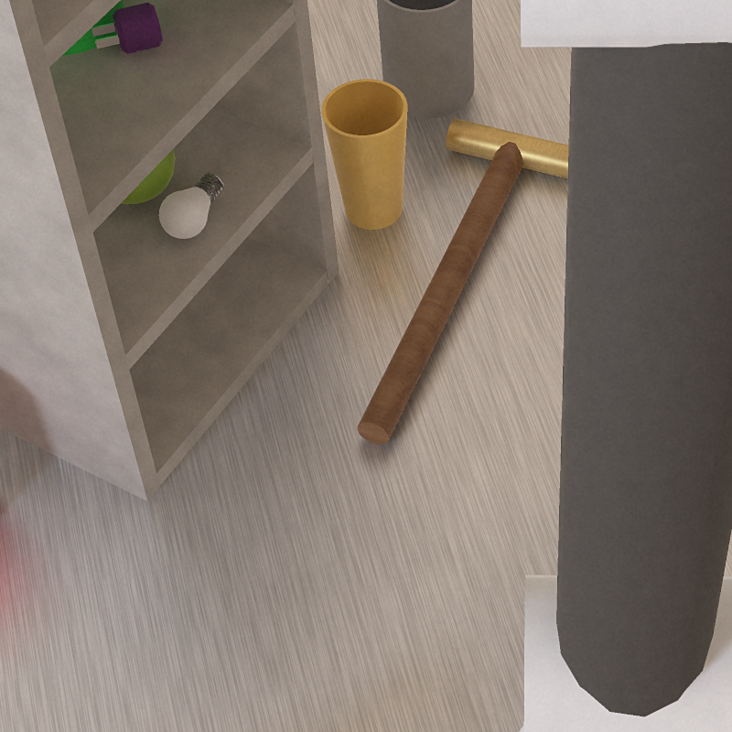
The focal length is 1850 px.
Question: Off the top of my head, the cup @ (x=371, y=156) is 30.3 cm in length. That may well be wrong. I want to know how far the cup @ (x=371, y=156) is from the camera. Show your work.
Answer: Real span: about 12.0 cm
Edges: (364, 79), (364, 228)
Span in the image = 228 - 79 = 149 px
Distance = focal length * real span / span in the image = 1850 * 12.0 / 149 = 149.0 cm
